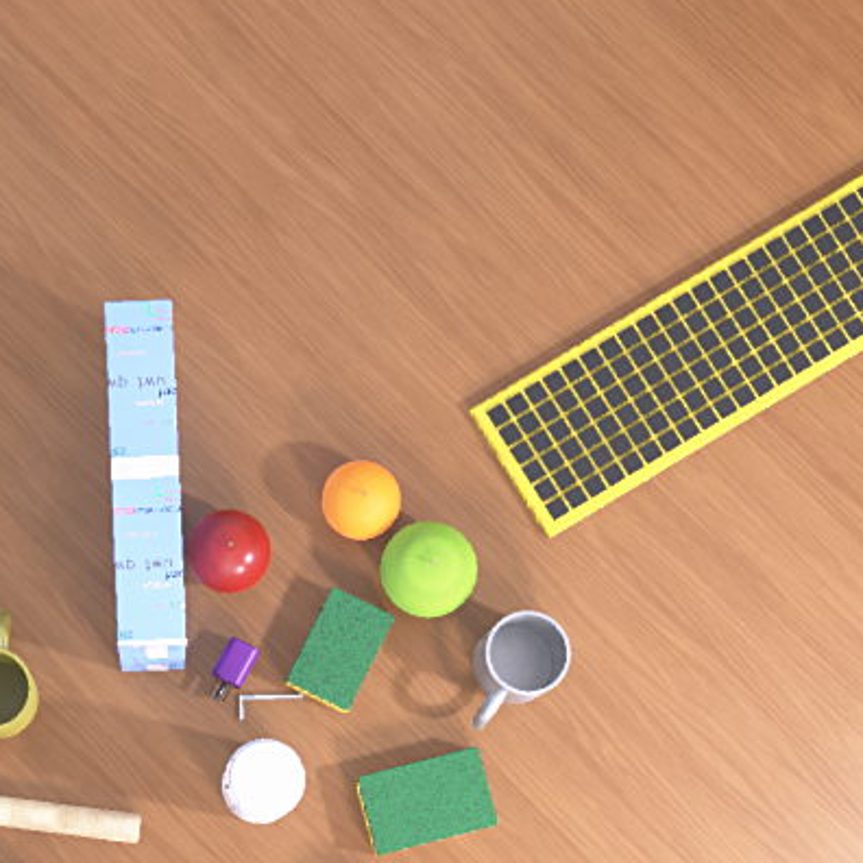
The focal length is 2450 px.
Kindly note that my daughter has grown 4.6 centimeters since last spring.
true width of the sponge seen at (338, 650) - 6 centimeters.
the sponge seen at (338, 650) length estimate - 9 centimeters.
